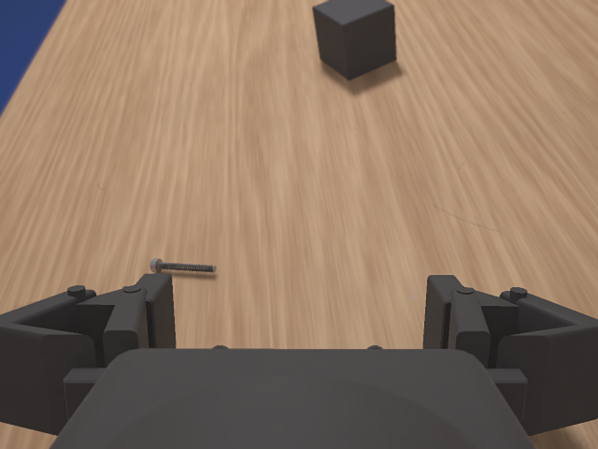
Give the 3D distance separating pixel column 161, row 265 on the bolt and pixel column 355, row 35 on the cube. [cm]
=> 15.9 centimeters
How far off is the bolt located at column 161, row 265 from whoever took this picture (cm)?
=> 21.4 centimeters
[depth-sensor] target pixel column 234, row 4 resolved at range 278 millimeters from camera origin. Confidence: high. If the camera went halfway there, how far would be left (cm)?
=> 13.9 centimeters
